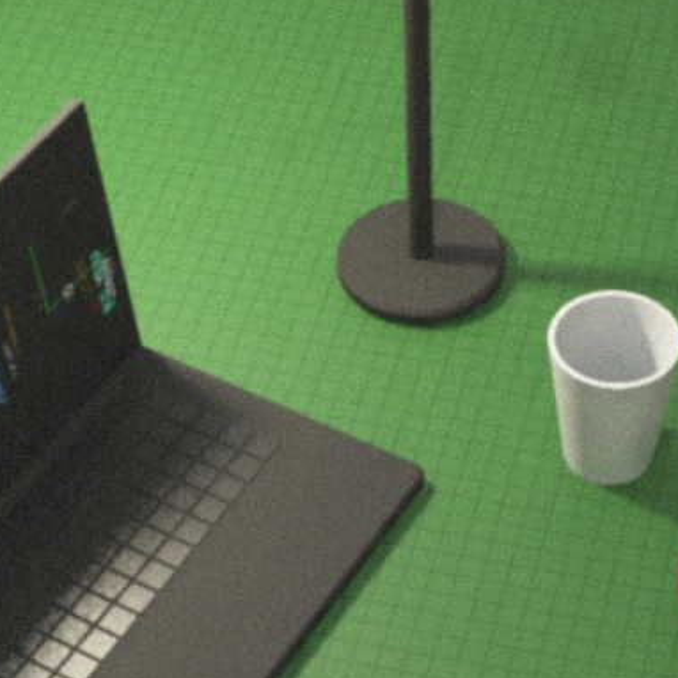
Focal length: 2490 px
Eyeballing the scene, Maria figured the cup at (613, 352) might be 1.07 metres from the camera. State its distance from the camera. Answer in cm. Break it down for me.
Actual size ≈ 11.7 cm
Edge pixels: (614, 291), (614, 483)
Apparent size = 483 - 291 = 192 px
Depth = focal length * actual size / apparent size = 2490 * 11.7 / 192 = 151.7 cm
